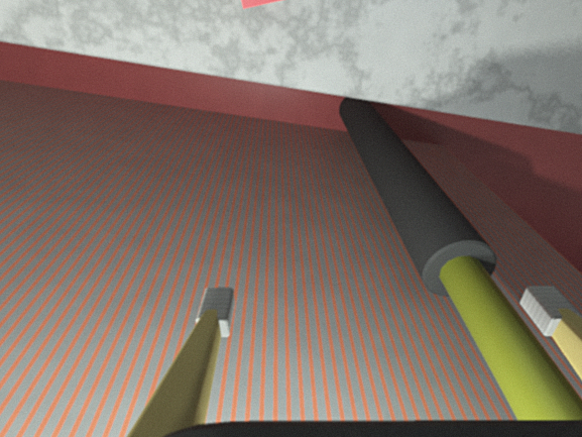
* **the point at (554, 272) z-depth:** 0.591 m
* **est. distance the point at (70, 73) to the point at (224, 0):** 0.889 m
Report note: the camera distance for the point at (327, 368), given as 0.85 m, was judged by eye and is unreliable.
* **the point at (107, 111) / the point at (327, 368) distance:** 0.841 m
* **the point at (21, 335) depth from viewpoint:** 0.345 m
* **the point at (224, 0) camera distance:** 0.295 m
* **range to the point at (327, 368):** 0.366 m
